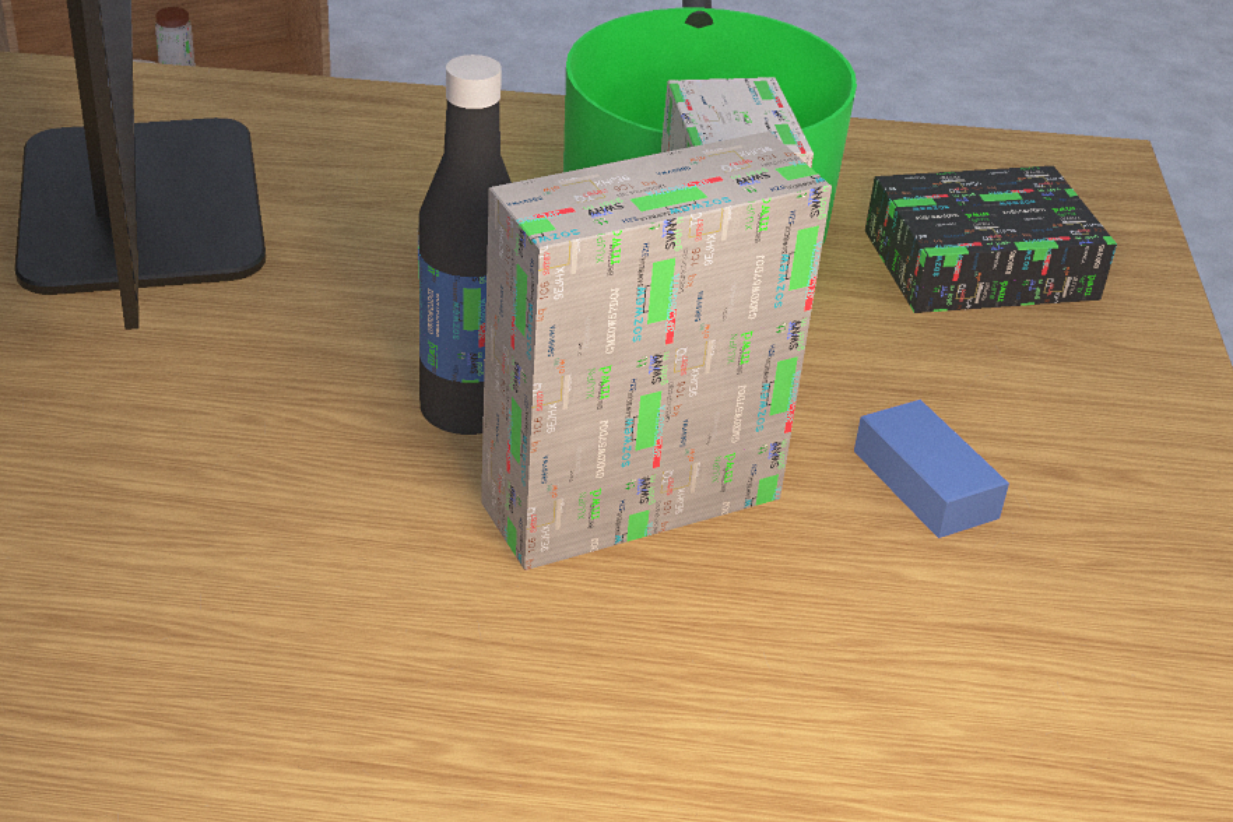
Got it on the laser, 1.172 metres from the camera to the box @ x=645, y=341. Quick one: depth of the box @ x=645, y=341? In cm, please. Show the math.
Depth ≈ 117.2 cm (as stated)
Answer: 117.2 cm
